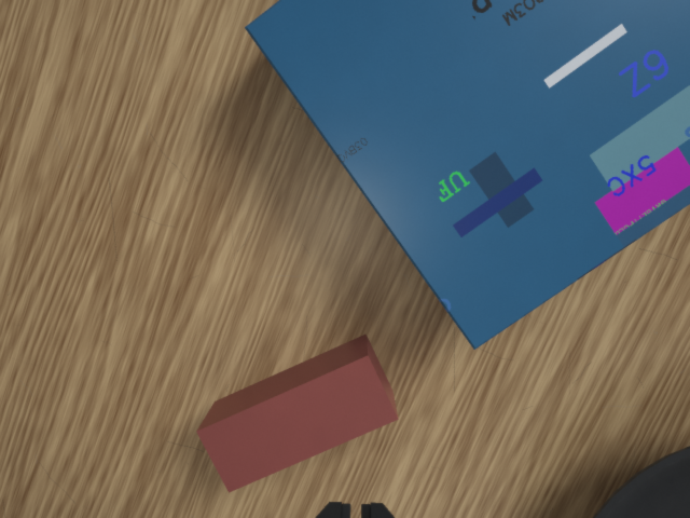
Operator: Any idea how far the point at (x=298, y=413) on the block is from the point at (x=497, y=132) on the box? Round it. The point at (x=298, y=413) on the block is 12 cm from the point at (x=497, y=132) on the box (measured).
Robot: 12 cm
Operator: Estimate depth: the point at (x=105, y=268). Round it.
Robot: 22 cm
